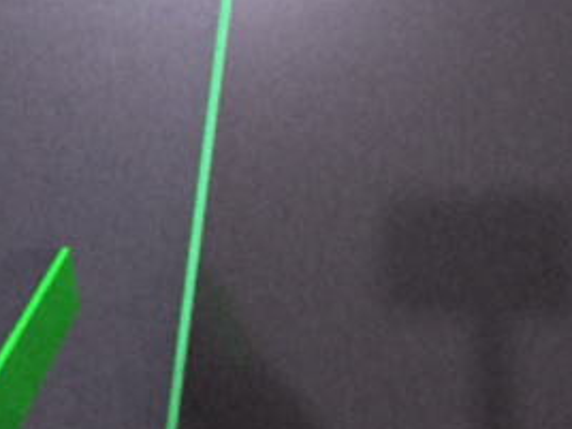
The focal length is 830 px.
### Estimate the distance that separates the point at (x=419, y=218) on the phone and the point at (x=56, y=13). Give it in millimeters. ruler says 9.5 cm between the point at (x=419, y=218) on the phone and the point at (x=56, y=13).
95 millimetres.

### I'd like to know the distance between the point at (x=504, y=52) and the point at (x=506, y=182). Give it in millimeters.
Approximately 26 millimetres.

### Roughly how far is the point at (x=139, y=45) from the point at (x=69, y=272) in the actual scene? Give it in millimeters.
Approximately 64 millimetres.

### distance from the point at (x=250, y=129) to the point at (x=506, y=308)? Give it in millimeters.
Approximately 61 millimetres.

